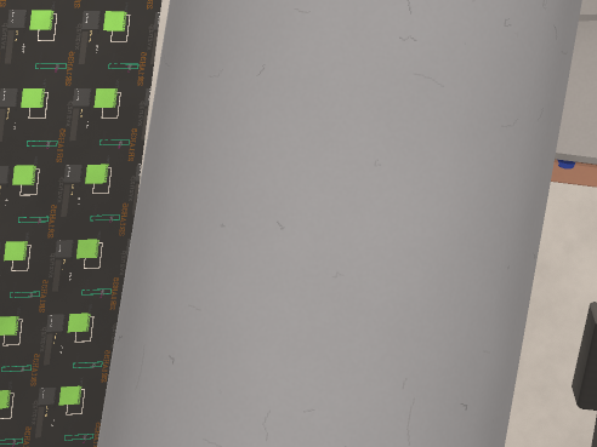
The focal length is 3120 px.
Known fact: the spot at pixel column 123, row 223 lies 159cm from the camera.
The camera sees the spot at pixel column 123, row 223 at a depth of 159cm.
